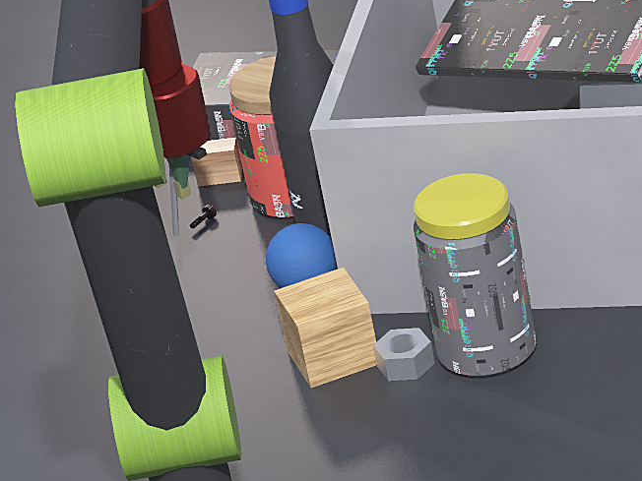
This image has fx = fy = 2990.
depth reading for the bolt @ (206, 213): 2.48 meters
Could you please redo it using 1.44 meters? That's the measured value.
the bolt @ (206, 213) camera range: 1.44 meters
